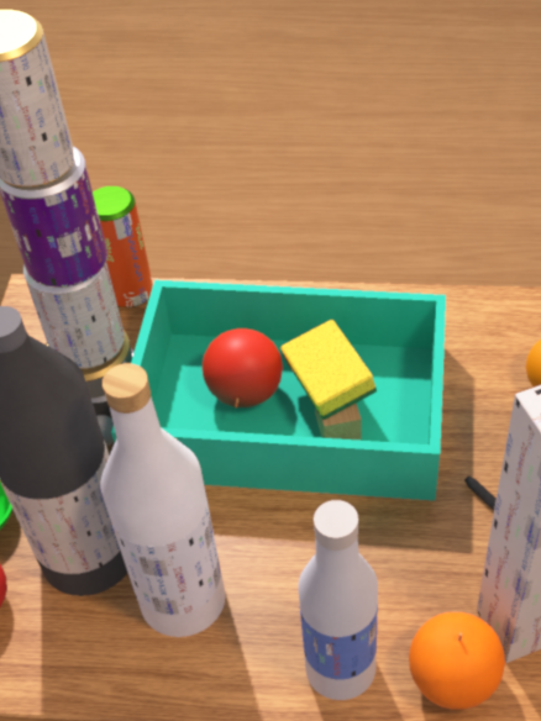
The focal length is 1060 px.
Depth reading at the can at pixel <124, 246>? about 112 cm
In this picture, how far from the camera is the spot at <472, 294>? about 117 cm
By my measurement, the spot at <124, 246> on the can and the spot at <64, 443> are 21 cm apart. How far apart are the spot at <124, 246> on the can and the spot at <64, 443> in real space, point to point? 21 cm
